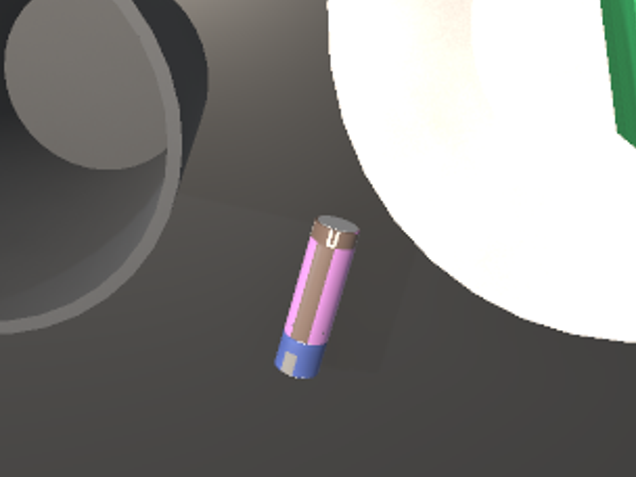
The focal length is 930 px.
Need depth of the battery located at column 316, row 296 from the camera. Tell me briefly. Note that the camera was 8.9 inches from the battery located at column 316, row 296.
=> I'll go with the given 8.9 inches.
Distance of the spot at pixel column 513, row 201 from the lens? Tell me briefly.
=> The camera is 8.6 inches from the spot at pixel column 513, row 201.
